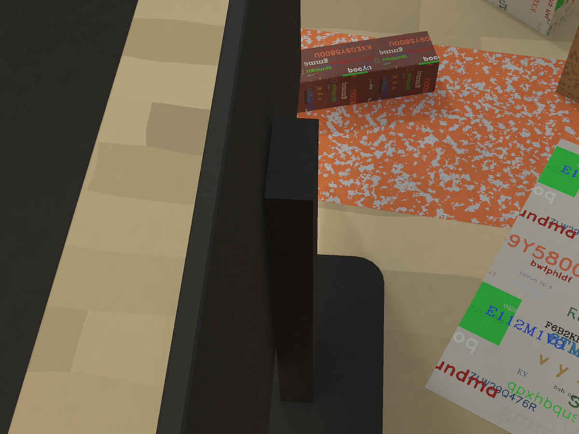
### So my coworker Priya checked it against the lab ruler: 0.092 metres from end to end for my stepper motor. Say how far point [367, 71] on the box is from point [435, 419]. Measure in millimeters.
336

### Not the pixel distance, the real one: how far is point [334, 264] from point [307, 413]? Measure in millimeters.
135

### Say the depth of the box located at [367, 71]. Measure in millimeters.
804

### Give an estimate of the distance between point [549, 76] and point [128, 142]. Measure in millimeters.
428

